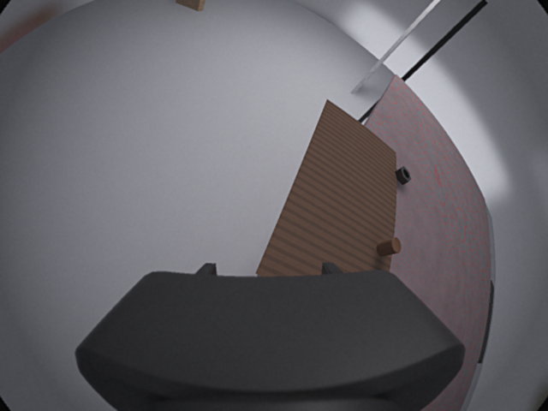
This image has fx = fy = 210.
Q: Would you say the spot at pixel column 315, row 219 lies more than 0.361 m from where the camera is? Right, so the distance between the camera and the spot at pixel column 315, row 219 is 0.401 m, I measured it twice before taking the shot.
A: Yes
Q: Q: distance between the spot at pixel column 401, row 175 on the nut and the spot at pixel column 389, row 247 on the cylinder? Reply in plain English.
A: As the crow flies, the spot at pixel column 401, row 175 on the nut to the spot at pixel column 389, row 247 on the cylinder is 0.278 m.
